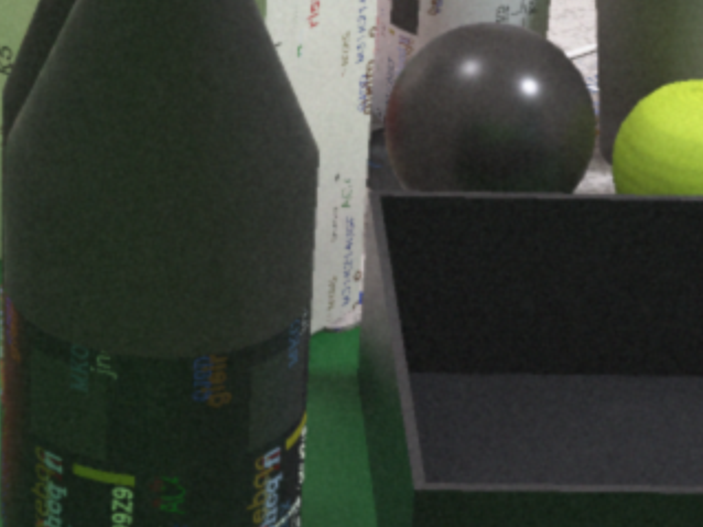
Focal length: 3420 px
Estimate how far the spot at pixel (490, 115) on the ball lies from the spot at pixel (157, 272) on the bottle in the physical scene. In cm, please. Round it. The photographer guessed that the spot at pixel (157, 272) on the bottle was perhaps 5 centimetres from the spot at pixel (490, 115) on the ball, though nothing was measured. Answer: Approximately 36 centimetres.
